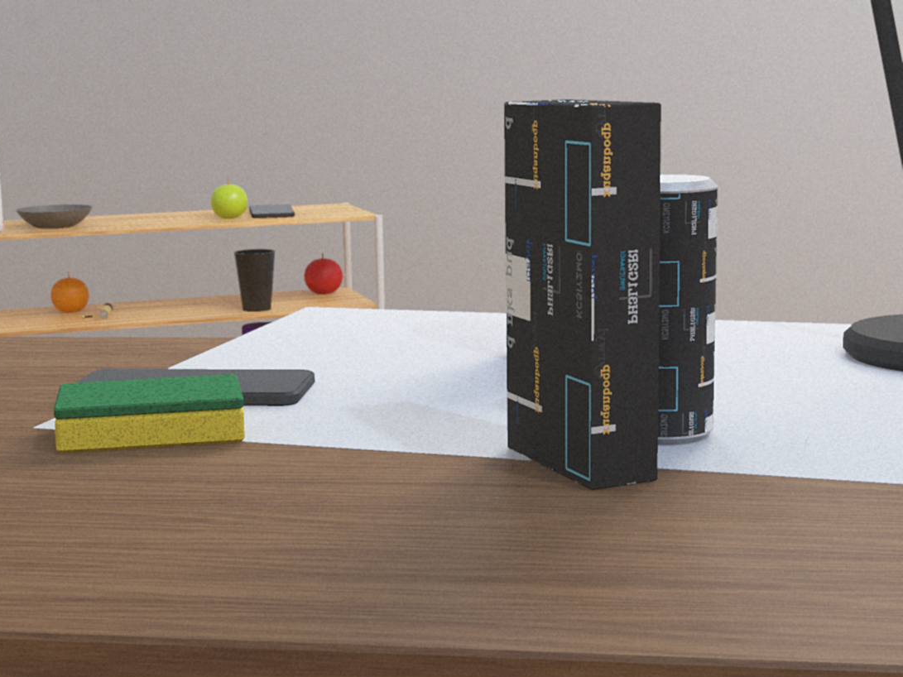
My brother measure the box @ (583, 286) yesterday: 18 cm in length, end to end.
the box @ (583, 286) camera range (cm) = 70
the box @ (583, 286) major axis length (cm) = 18
